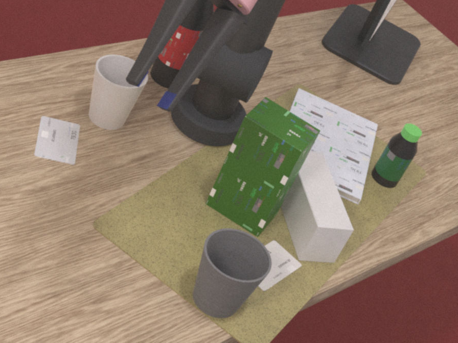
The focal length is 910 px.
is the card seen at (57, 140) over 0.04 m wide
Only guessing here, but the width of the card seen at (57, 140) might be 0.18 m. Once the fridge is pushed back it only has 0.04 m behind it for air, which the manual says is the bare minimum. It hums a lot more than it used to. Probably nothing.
Yes.
